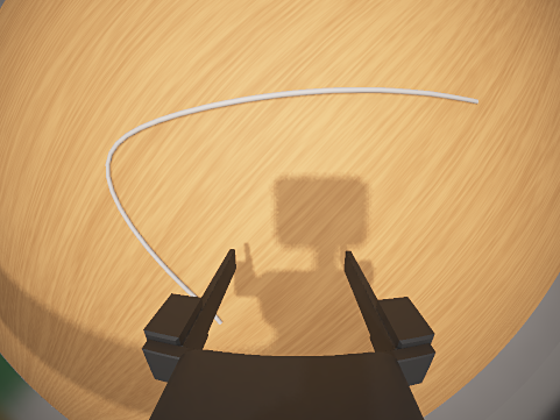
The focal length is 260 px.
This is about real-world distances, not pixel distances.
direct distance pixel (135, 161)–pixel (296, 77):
14.3 centimetres.
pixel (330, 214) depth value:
19.3 centimetres.
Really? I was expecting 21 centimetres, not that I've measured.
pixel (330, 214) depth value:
19.3 centimetres.
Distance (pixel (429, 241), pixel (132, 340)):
31.7 centimetres.
